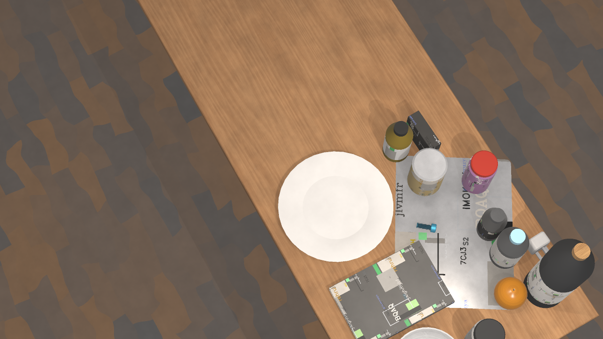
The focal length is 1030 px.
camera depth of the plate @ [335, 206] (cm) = 221
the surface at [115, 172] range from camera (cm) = 301
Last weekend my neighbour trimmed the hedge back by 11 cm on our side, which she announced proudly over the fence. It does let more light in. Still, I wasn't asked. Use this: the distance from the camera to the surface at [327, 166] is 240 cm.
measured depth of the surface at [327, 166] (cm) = 240
